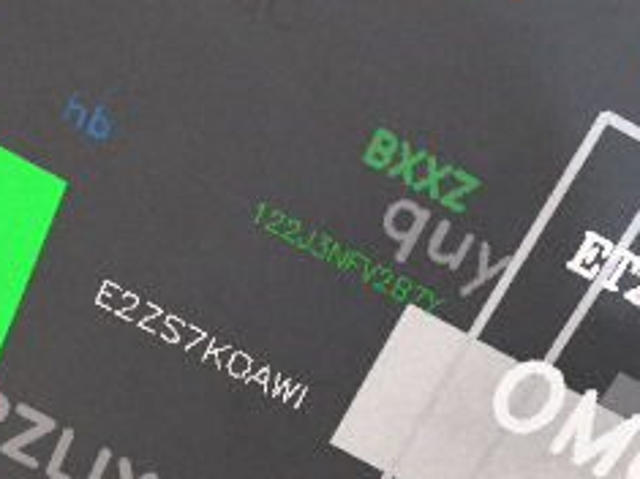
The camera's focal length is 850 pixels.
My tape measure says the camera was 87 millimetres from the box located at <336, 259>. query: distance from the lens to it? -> 87 millimetres
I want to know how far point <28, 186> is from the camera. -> approx. 91 millimetres
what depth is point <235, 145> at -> approx. 86 millimetres
